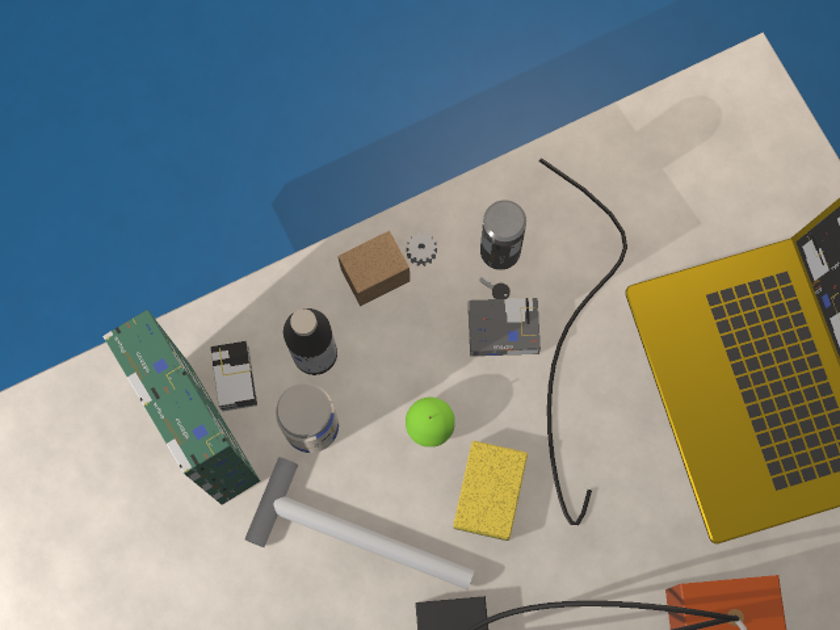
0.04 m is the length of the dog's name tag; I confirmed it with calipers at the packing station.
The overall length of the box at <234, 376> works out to 0.08 m.
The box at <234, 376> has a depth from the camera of 1.82 m.
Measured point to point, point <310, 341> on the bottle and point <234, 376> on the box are 0.15 m apart.
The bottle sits 1.73 m from the camera.
